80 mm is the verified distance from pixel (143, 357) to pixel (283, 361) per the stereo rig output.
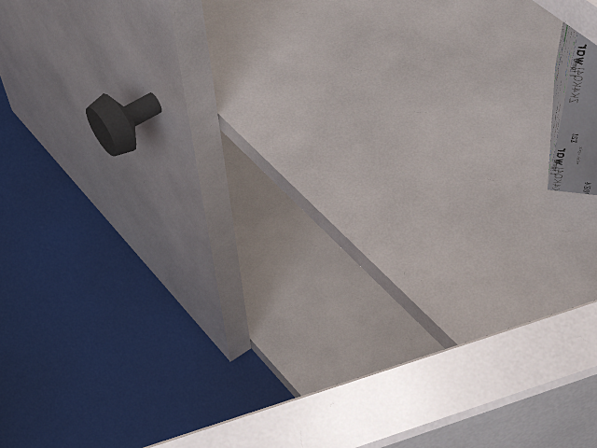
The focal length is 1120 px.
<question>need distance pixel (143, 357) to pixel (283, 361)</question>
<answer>Using the given value, 80 mm.</answer>
